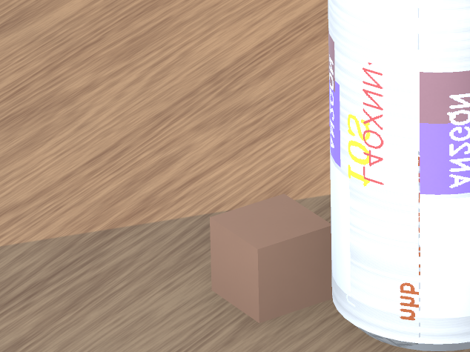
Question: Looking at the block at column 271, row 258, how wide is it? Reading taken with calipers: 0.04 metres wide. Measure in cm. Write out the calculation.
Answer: Real size ≈ 4.0 cm (given)
There's nothing to calculate: the width is 4.0 cm.
